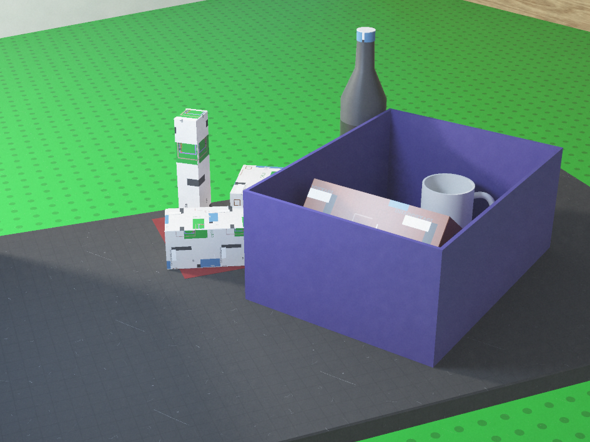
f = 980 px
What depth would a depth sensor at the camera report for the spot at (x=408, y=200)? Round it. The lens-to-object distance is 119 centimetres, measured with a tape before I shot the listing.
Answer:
Depth: 119 centimetres.
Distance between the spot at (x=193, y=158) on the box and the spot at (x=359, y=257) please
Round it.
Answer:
27 centimetres
